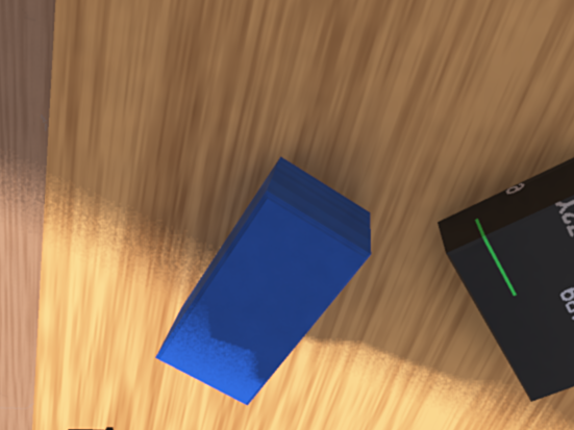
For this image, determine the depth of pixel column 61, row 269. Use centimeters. approximately 19.7 cm
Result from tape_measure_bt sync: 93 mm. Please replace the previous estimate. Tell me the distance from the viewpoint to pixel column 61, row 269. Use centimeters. 9.3 cm
